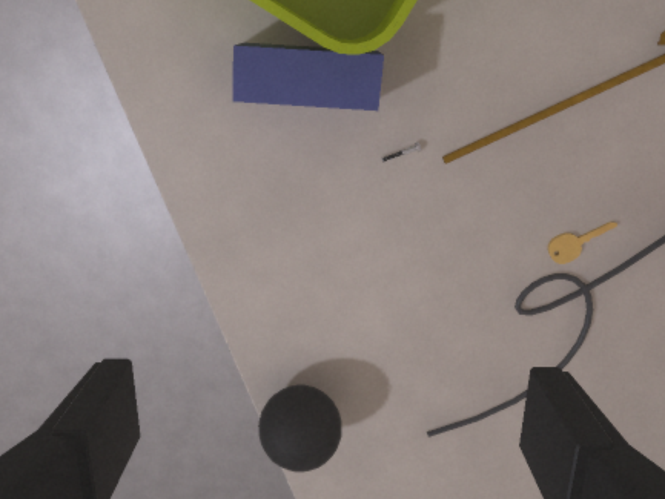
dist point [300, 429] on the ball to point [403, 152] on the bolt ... 215 millimetres
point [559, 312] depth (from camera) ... 470 millimetres
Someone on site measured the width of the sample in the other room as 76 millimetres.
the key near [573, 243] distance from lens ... 445 millimetres
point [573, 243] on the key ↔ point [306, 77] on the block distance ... 235 millimetres
